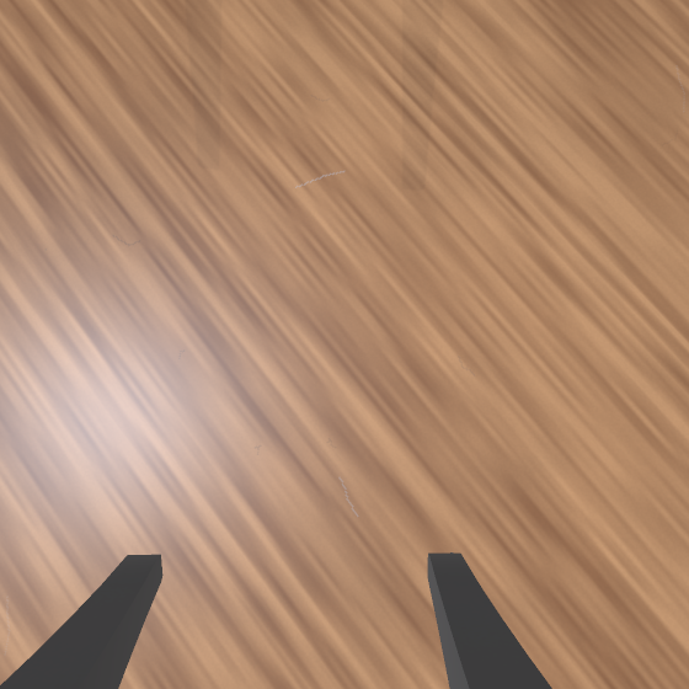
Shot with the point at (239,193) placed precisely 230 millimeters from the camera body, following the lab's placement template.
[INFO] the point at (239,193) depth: 230 millimeters
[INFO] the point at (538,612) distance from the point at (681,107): 185 millimeters
